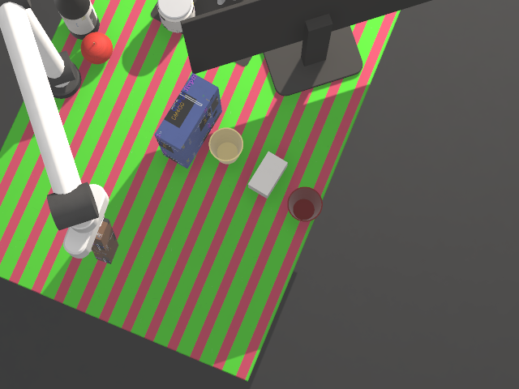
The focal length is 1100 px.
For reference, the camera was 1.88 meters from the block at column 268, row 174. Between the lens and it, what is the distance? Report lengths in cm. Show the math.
Depth ~ 188.0 cm (your figure)
No estimate is needed, so the answer is 188.0 cm.
